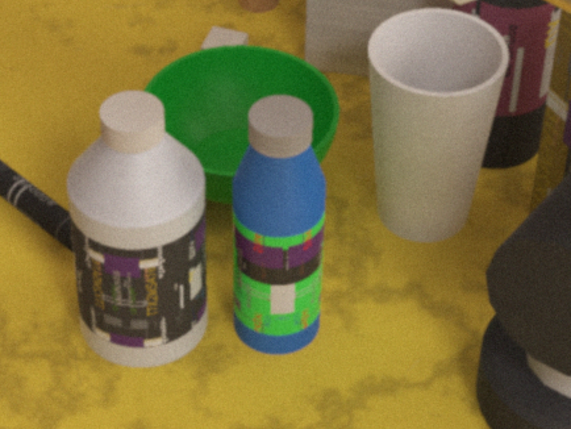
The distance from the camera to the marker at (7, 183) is 38.1 inches.
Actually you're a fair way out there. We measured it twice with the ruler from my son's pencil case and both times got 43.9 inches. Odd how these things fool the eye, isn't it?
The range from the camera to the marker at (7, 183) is 43.9 inches.
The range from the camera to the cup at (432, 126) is 40.5 inches.
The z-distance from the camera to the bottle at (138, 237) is 37.6 inches.
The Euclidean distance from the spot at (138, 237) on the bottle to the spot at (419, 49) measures 9.3 inches.
